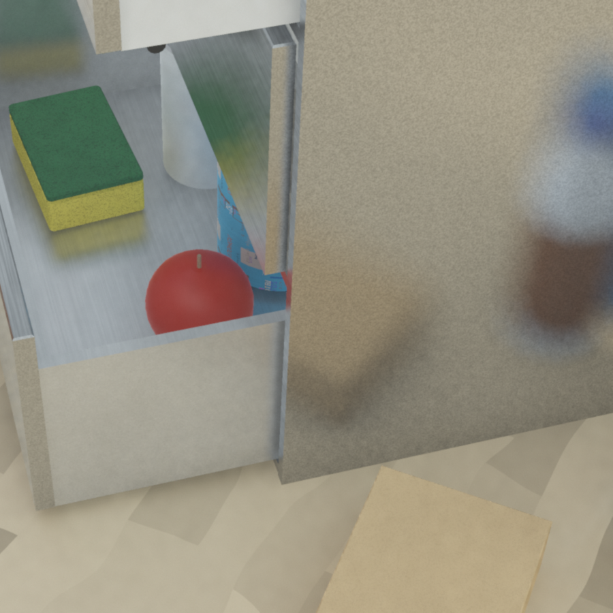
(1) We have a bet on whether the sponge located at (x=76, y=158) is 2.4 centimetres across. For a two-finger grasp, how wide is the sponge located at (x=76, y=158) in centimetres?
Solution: 7.7
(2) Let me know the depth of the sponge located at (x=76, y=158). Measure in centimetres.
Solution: 110.2
